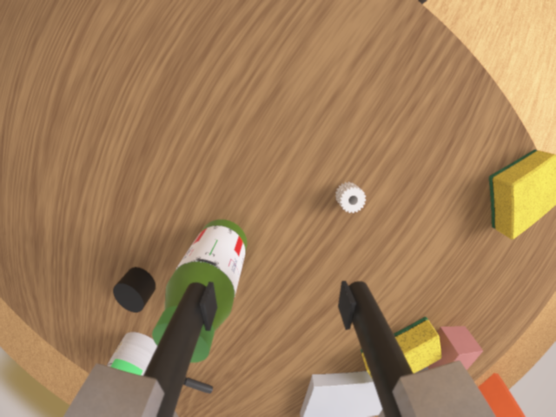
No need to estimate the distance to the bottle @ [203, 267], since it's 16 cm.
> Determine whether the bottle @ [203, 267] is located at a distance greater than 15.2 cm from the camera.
yes
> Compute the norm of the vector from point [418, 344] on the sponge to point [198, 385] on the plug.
The 3D distance between point [418, 344] on the sponge and point [198, 385] on the plug comes to 34 cm.
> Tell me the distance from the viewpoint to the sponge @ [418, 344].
The camera is separated from the sponge @ [418, 344] by 25.7 cm.
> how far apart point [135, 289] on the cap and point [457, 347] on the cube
The Euclidean distance from point [135, 289] on the cap to point [457, 347] on the cube measures 42.7 cm.
